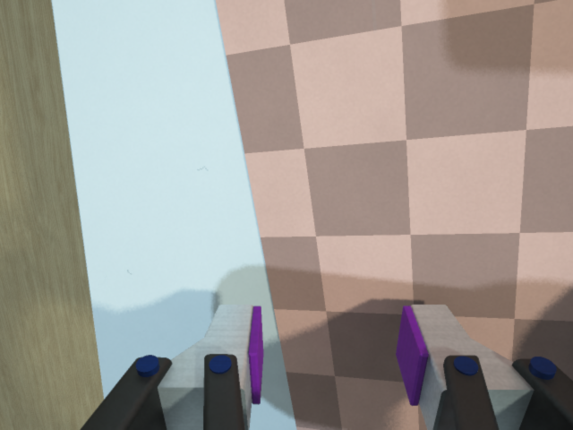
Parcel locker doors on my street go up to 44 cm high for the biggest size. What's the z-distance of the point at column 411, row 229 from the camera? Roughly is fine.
11 cm
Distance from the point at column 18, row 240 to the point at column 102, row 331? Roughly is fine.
113 cm
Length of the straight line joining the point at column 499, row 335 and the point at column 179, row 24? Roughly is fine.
11 cm
